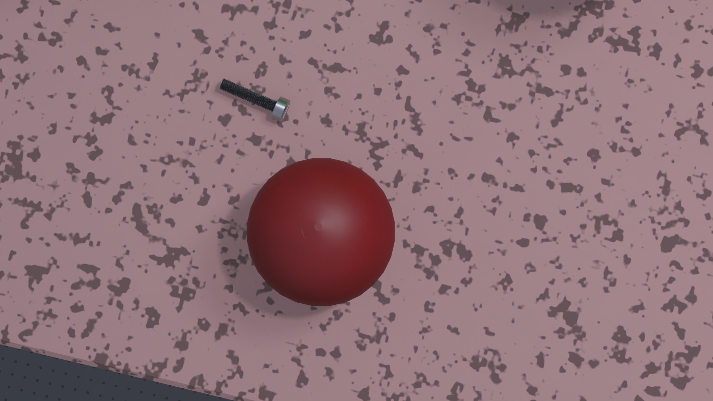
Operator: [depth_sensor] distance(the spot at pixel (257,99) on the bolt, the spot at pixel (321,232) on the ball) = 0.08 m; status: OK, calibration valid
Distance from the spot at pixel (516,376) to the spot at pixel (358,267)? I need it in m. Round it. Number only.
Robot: 0.09
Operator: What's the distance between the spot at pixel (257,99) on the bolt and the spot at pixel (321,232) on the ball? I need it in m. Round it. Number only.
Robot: 0.08
